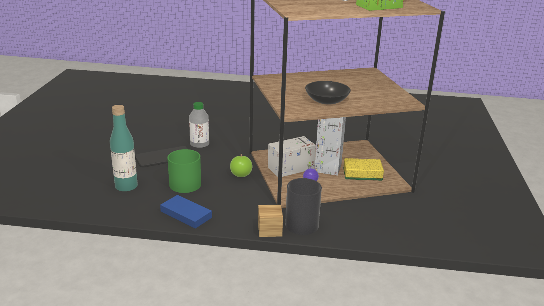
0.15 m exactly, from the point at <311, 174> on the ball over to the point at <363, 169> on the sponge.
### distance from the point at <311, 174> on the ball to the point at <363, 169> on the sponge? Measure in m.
0.15

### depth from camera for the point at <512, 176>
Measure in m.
1.59

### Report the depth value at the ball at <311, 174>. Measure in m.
1.49

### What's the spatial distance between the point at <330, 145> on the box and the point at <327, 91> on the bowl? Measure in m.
0.16

